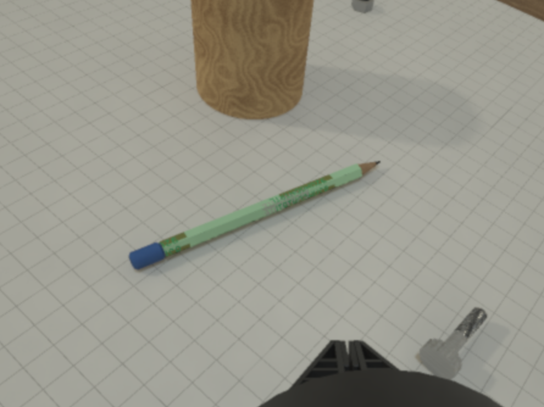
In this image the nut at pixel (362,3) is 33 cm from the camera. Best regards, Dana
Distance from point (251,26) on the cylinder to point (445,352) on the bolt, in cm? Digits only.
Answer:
15.1
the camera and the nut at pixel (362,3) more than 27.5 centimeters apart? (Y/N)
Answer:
Y
